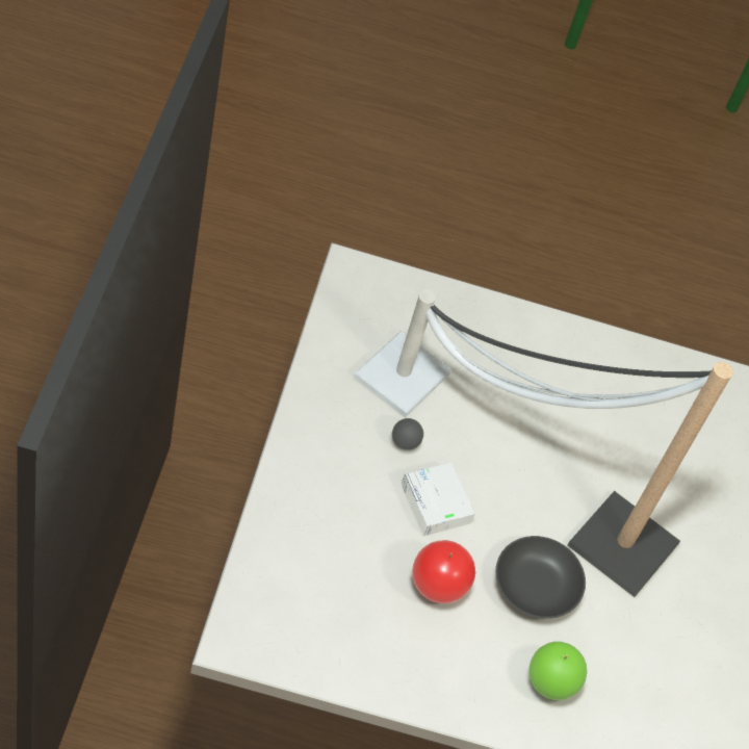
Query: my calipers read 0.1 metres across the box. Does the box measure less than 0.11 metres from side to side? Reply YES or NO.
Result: YES
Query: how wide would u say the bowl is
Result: 0.16 metres
